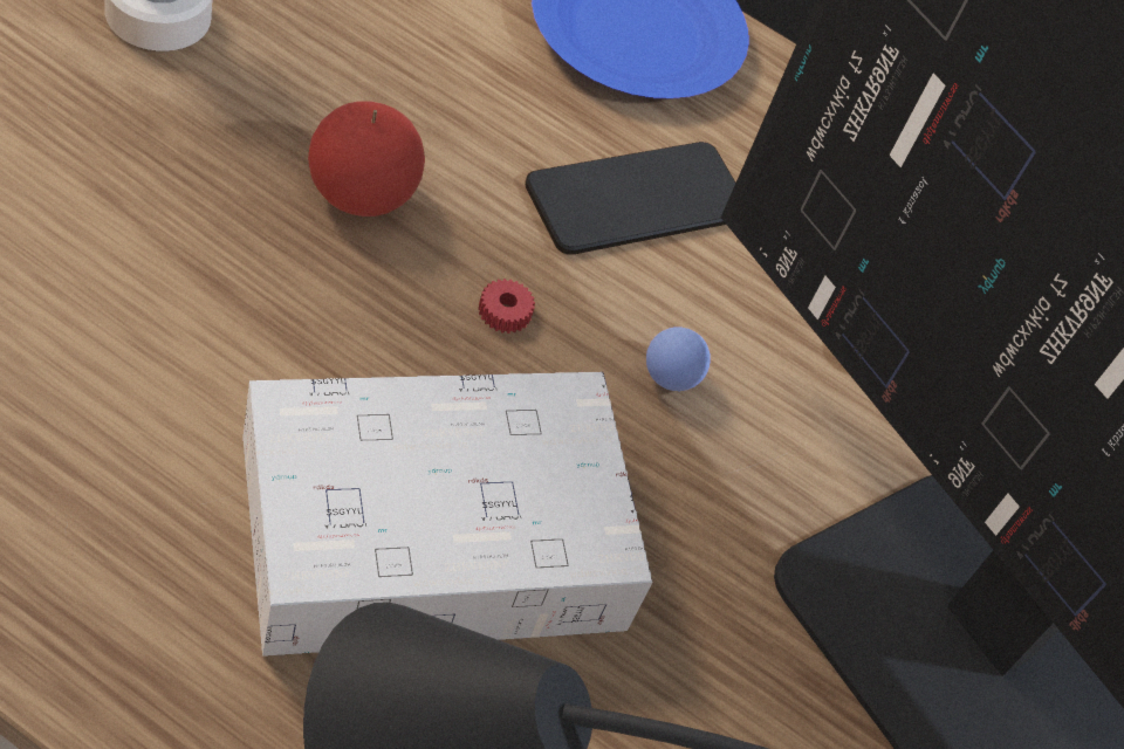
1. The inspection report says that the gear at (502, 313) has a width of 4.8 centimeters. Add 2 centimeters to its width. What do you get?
6.8 centimeters
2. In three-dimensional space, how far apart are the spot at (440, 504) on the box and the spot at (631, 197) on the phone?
44.7 centimeters
